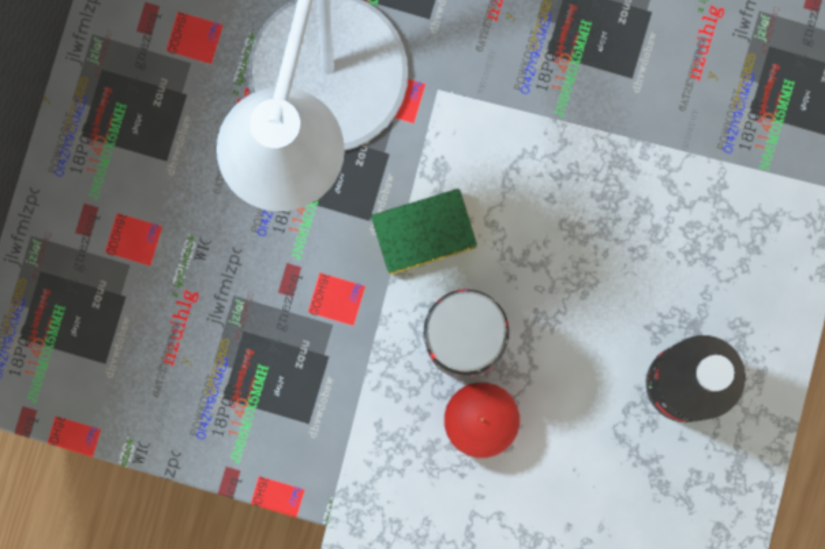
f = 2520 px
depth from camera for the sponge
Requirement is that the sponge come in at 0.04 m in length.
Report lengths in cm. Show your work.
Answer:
Real size ≈ 8.9 cm
Edges: (379, 245), (468, 217)
Size in pixels = √((468 − 379)² + (245 − 217)²) = 93 px
Depth = focal length × real size ÷ size in pixels = 2520 × 8.9 ÷ 93 = 241.2 cm
